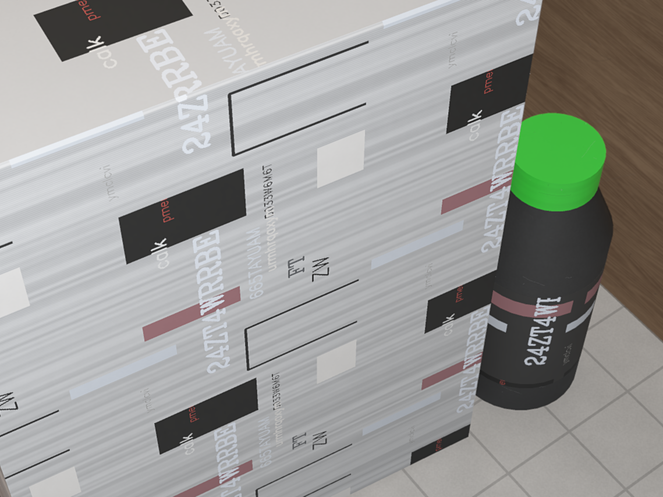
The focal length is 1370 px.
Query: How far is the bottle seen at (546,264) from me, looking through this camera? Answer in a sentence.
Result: The range from the camera to the bottle seen at (546,264) is 0.438 m.
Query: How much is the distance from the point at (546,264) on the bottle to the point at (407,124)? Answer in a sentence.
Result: Taking depth into account, the point at (546,264) on the bottle and the point at (407,124) are 0.114 m apart.
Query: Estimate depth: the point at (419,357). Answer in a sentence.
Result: The camera sees the point at (419,357) at a depth of 0.433 m.
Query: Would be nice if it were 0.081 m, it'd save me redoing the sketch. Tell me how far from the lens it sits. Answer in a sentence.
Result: The range from the camera to the point at (419,357) is 0.433 m.
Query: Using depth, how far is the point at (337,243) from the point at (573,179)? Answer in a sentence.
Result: In the real scene, the point at (337,243) and the point at (573,179) are separated by 0.092 m, point to point.
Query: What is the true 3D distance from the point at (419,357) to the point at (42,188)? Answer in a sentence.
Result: The Euclidean distance from the point at (419,357) to the point at (42,188) measures 0.173 m.
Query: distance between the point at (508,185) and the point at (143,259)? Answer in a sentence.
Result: The segment joining the point at (508,185) and the point at (143,259) has a length of 0.114 m.
